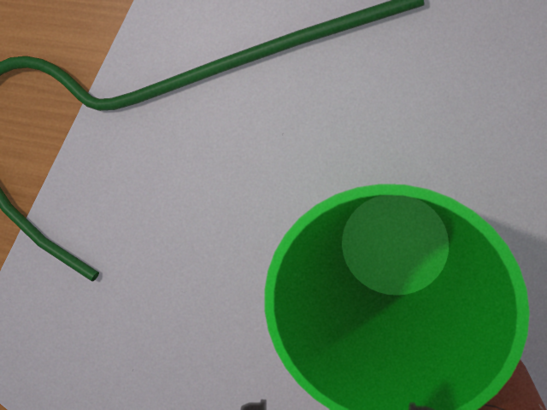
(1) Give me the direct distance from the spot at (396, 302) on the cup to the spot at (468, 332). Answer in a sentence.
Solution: That's roughly 0.05 metres.
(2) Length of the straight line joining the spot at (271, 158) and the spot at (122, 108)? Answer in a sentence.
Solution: That's roughly 0.08 metres.
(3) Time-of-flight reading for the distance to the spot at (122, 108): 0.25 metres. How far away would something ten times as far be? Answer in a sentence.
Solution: It works out to 2.5 metres.
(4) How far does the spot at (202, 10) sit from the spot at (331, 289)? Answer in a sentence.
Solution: I get 0.14 metres.
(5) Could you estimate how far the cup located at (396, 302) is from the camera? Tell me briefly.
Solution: 0.22 metres from the camera.
